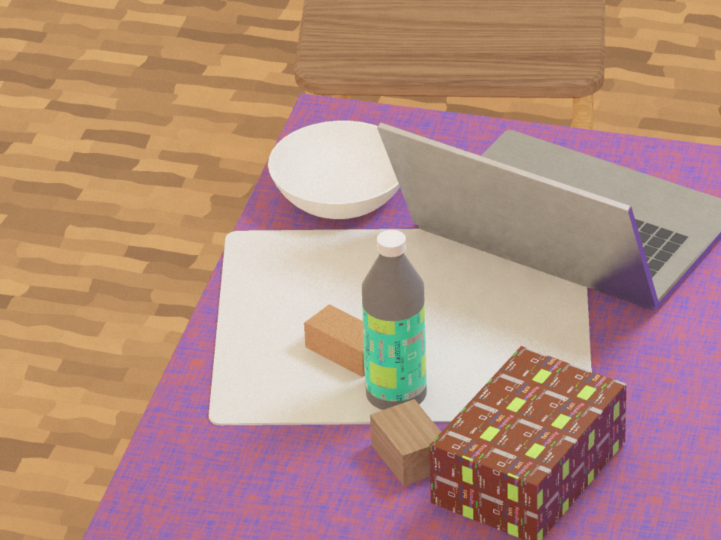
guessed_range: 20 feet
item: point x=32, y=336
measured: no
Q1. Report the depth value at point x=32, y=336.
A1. 15.9 feet.

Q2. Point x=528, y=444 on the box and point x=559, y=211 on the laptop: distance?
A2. approx 1.1 feet

